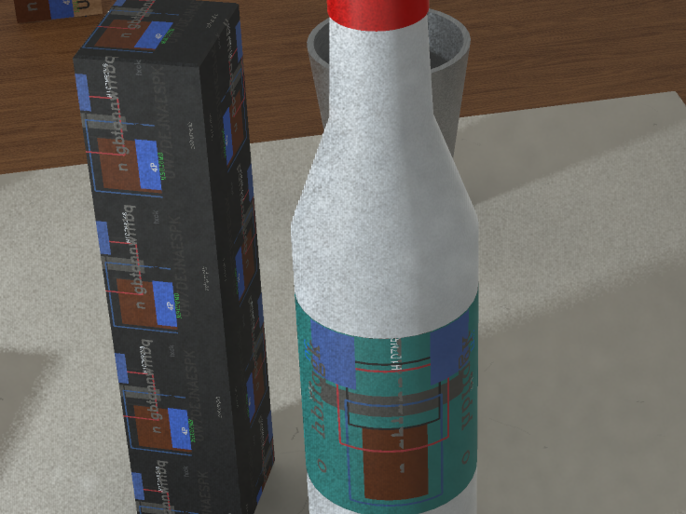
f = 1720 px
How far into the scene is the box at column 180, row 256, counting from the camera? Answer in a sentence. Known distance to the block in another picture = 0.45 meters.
Seen from the camera, the box at column 180, row 256 lies at a depth of 0.562 meters.

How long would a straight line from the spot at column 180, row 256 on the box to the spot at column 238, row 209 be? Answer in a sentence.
The Euclidean distance from the spot at column 180, row 256 on the box to the spot at column 238, row 209 measures 0.029 meters.

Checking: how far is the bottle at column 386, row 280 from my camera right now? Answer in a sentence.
Along the camera's viewing axis, the bottle at column 386, row 280 is 0.524 meters out.

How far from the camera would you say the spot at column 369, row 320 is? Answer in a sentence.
Along the camera's viewing axis, the spot at column 369, row 320 is 0.533 meters out.

